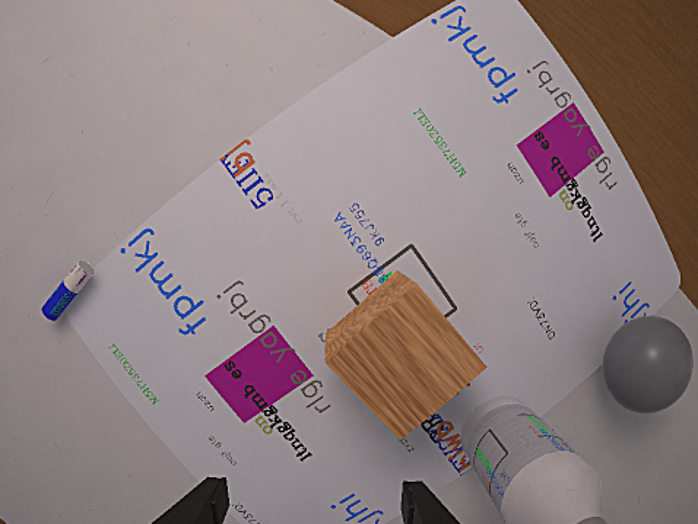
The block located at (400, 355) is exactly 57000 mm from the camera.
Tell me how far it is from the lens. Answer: It looks closer to 230 mm, so I'd double-check that 57000 mm.
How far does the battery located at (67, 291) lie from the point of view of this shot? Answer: The camera is 265 mm from the battery located at (67, 291).
